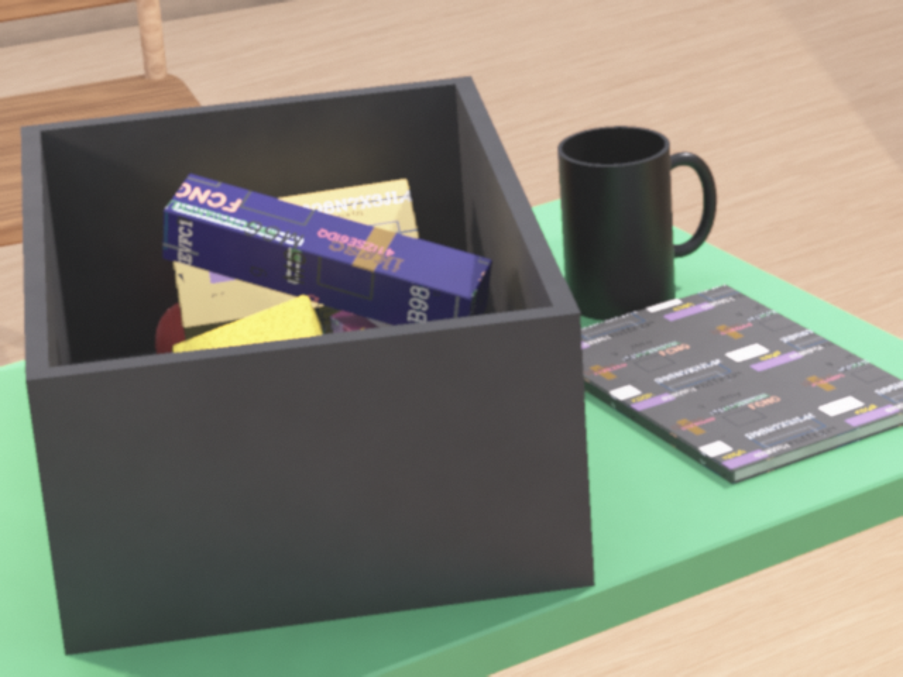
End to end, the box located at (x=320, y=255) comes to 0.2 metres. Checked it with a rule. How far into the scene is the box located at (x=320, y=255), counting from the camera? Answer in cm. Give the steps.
Actual size ≈ 20.0 cm (as stated)
Edge pixels: (163, 213), (486, 305)
Size in pixels = √((486 - 163)² + (305 - 213)²) = 336 px
Focal length ≈ 2870 px
Distance = focal length · actual size / size in pixels = 2870 · 20.0 / 336 = 170.8 cm
